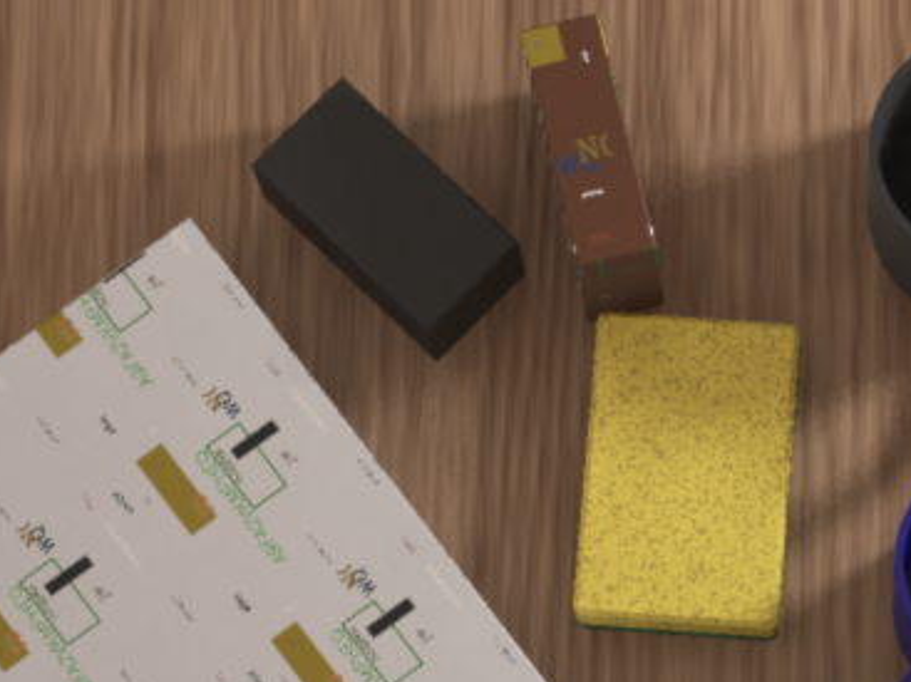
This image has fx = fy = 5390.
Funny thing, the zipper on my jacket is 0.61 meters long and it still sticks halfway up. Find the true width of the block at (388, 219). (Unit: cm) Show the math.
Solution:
Distance ≈ 183.9 cm
Edges: (340, 270), (437, 167)
Size in the image = √((437 - 340)² + (270 - 167)²) = 141 px
Physical size = distance · size in the image / focal length = 183.9 · 141 / 5390 = 4.8 cm
